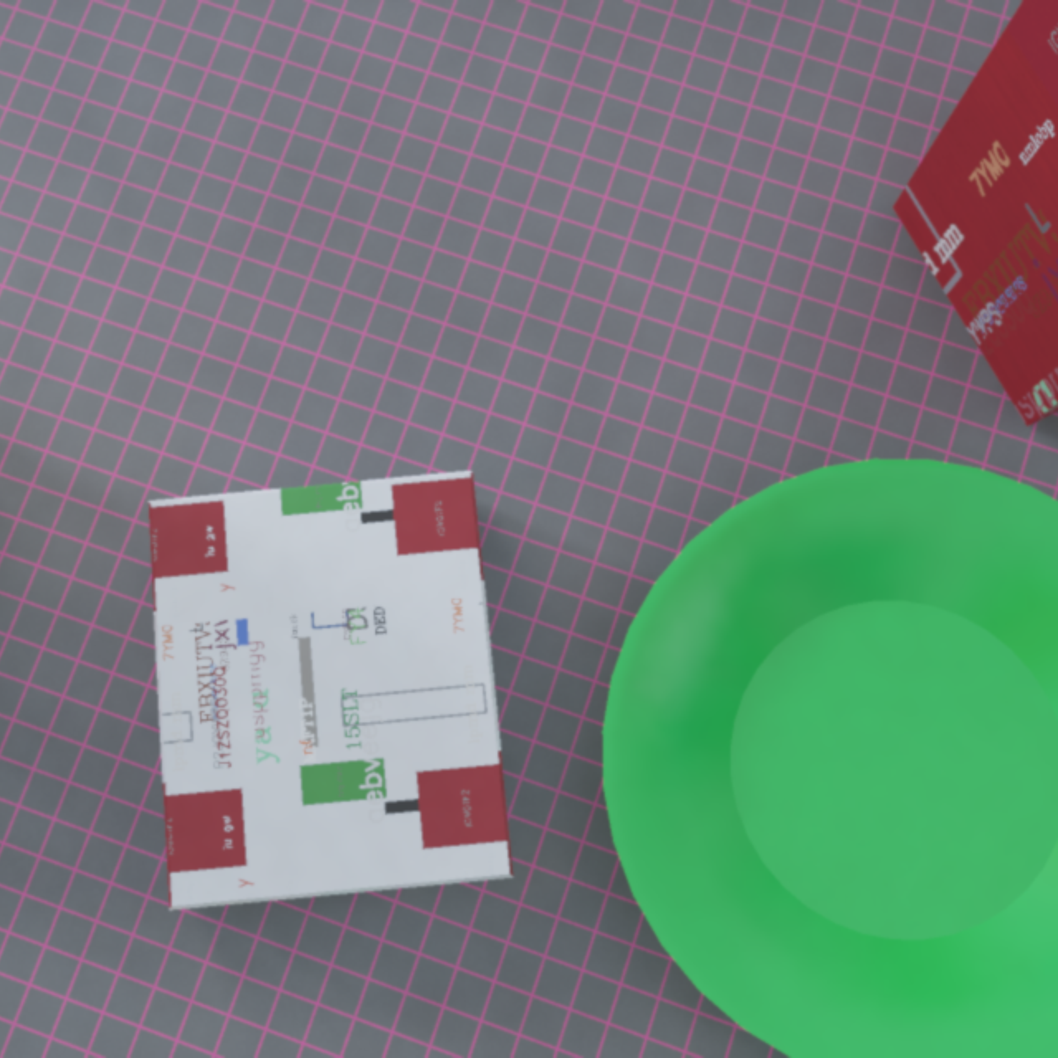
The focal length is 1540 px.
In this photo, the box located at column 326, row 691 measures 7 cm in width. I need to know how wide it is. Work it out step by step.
True span ≈ 7.0 cm, as given
So the width is 7.0 cm.
